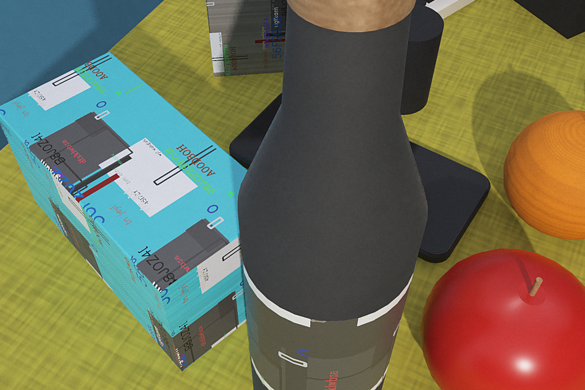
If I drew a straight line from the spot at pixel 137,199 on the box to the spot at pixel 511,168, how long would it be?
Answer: 194 mm
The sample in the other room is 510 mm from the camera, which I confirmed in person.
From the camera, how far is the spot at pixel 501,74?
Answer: 462 mm
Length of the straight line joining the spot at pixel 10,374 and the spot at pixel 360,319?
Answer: 196 mm
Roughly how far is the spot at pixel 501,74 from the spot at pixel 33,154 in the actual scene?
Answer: 311 mm
